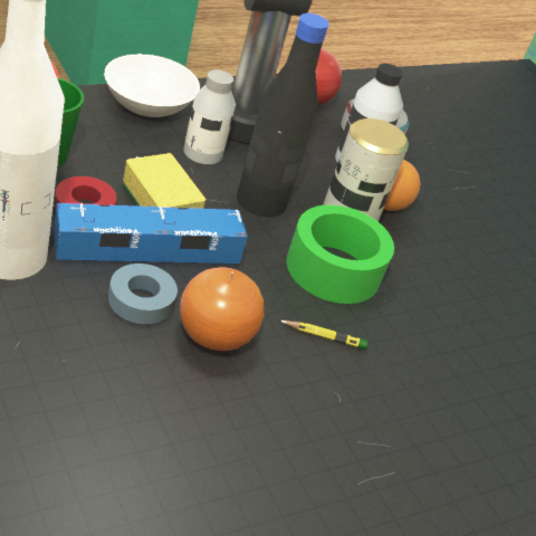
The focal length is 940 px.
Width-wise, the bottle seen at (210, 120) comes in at 4.8 cm.
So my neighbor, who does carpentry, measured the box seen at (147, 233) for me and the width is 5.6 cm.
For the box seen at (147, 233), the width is 5.6 cm.
